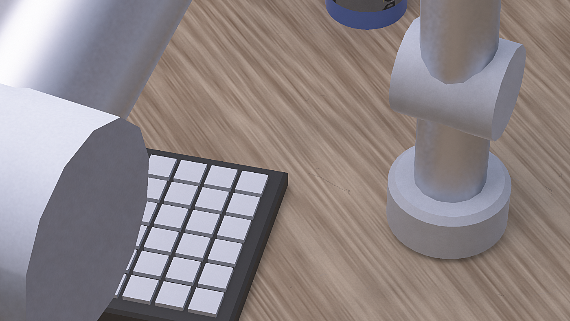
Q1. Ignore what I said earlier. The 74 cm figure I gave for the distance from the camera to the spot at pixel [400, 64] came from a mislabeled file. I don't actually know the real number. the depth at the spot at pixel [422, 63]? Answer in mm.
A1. About 895 millimeters

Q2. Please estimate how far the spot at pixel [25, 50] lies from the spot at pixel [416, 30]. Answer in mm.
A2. About 543 millimeters

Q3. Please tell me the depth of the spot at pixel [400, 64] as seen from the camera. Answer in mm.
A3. About 899 millimeters

